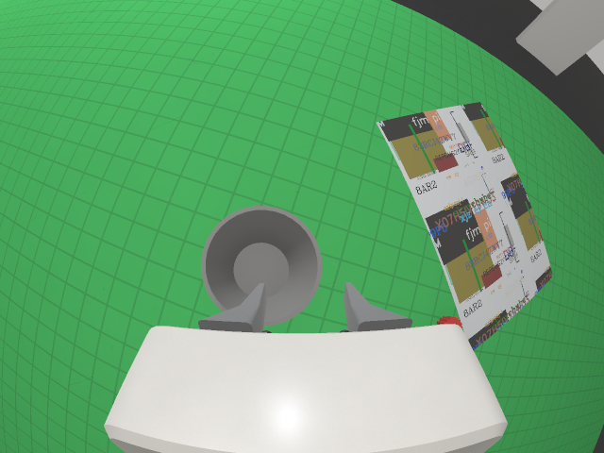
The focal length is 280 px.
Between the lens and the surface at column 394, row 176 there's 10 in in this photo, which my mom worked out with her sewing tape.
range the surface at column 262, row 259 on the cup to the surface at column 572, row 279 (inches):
17
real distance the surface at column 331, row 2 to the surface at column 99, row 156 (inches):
13
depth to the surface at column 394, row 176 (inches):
10
